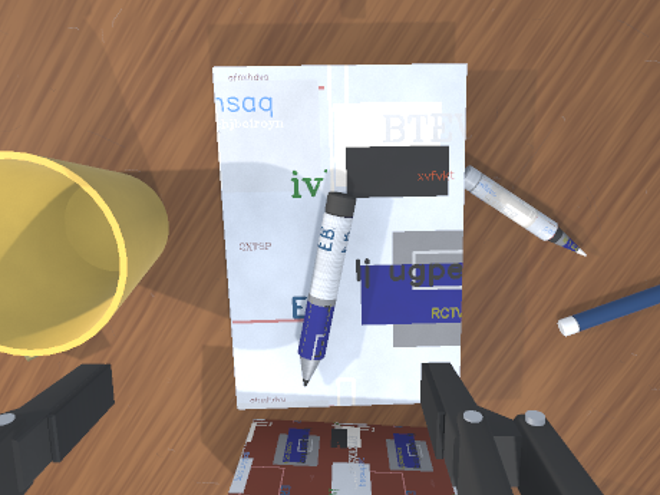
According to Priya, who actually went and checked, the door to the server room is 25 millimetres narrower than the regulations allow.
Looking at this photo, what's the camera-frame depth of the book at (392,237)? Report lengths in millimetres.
268 millimetres
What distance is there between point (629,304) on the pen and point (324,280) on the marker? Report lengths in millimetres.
192 millimetres
